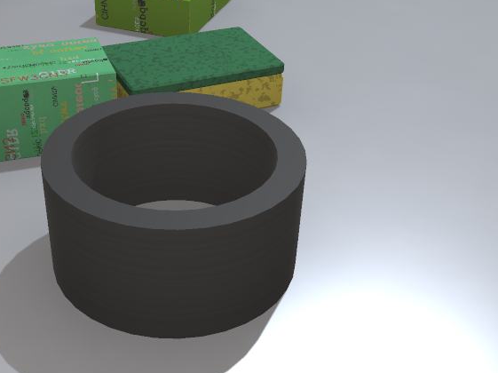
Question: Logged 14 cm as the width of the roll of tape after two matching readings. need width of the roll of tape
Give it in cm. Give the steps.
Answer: Physical size ≈ 14.0 cm (from the question)
So the width is 14.0 cm.
